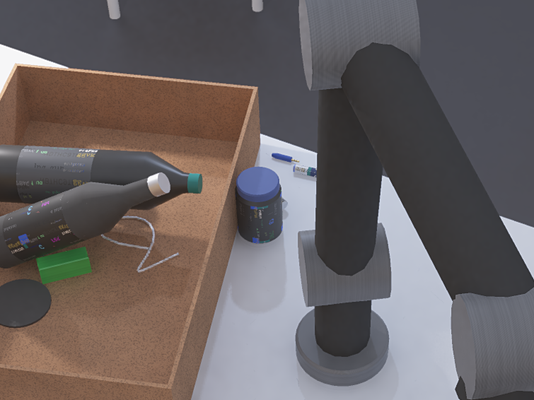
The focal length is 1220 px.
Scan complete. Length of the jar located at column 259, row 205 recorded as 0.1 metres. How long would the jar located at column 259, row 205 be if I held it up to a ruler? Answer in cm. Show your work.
Actual size ≈ 10.0 cm, as given
There's nothing to calculate: the length is 10.0 cm.
